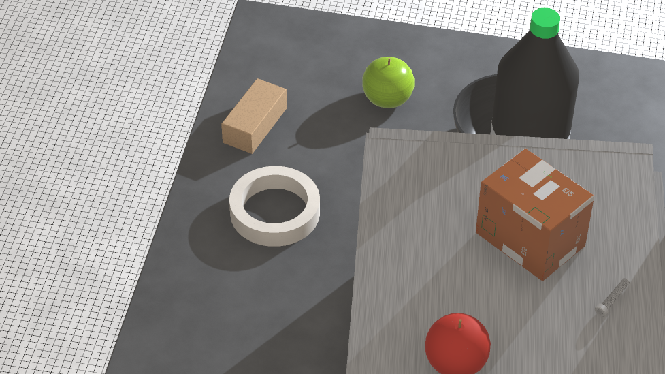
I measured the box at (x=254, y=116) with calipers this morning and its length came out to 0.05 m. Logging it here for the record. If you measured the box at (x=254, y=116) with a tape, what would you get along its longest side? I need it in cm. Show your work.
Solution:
Real size = 5.0 cm, as given
No estimate is needed, so the answer is 5.0 cm.
